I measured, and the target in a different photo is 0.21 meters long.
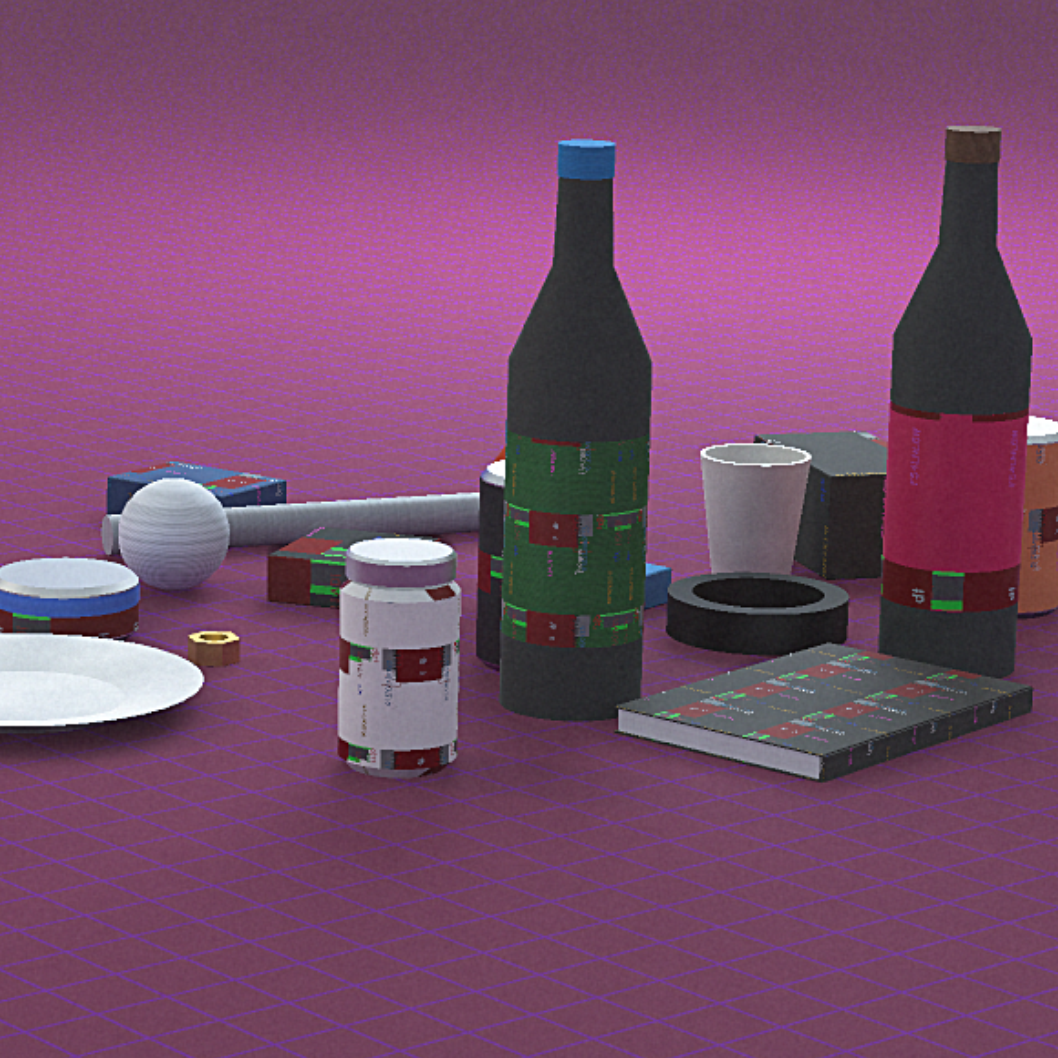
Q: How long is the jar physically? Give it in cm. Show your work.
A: Depth ~ 195.0 cm
Endpoints: (396, 776), (401, 539)
Apparent size = sqrt((401 - 396)**2 + (776 - 539)**2) = 237 px
Focal length ~ 3920 px
Actual size = depth * apparent size / focal length = 195.0 * 237 / 3920 = 11.8 cm
